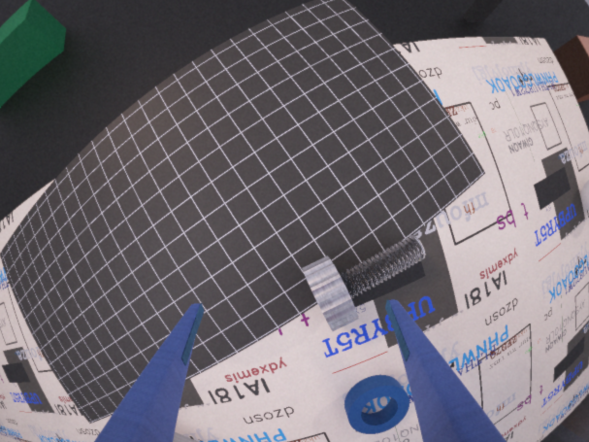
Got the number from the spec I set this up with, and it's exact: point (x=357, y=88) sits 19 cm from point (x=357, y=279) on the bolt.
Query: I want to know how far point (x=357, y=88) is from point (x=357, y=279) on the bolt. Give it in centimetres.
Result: 19 cm
